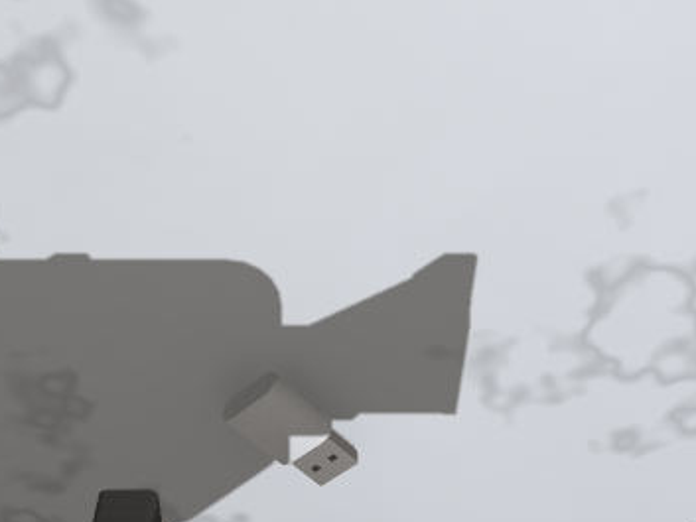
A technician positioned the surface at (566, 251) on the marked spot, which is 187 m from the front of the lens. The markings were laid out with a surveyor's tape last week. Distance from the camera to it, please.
About 187mm, going by the photo. Is 187 m a typo?
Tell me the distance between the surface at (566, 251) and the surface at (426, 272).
29mm
